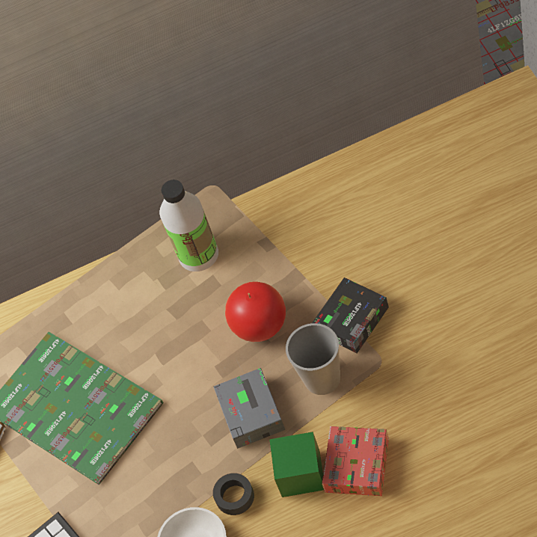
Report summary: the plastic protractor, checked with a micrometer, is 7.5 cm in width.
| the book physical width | 14 cm |
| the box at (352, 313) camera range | 217 cm |
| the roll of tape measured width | 5 cm |
